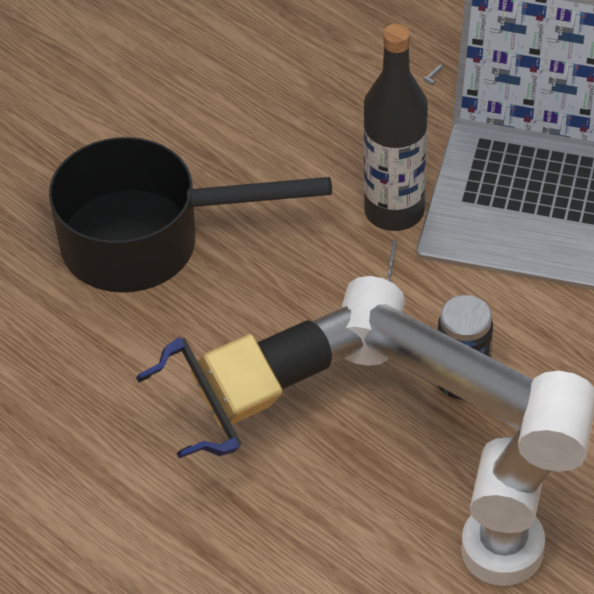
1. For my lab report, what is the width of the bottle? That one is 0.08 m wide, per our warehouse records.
0.08 m
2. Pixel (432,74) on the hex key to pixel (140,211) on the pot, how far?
0.47 m
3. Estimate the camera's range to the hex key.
3.03 m
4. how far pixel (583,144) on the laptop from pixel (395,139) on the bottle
0.34 m
